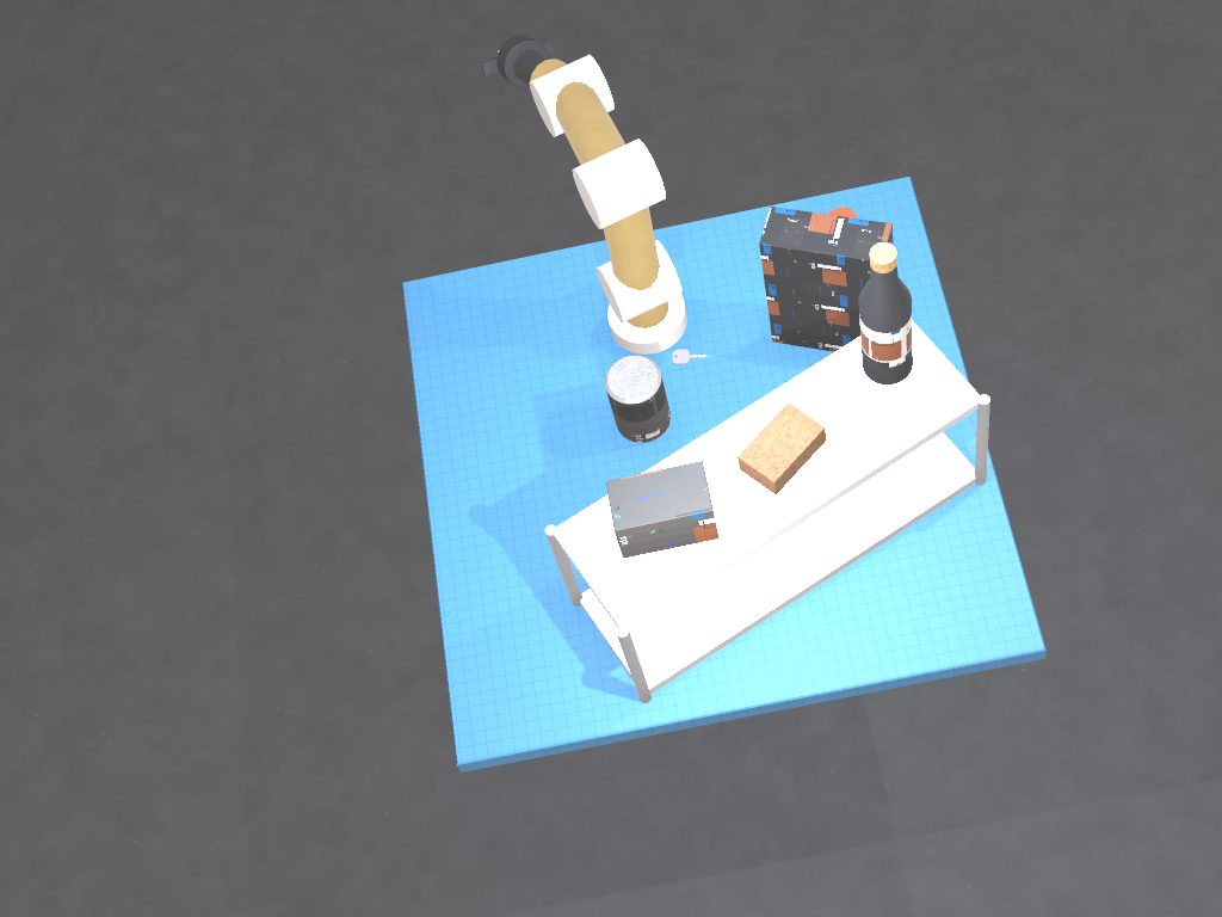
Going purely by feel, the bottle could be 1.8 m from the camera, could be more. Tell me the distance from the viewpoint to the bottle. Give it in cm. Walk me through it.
Physical span ≈ 5.8 cm
Opposite edges: (859, 314), (910, 312)
Span in pixels = √((910 − 859)² + (314 − 312)²) = 51 px
Focal length ≈ 1920 px
Distance from the camera = focal length × physical span / span in pixels = 1920 × 5.8 / 51 = 218.4 cm
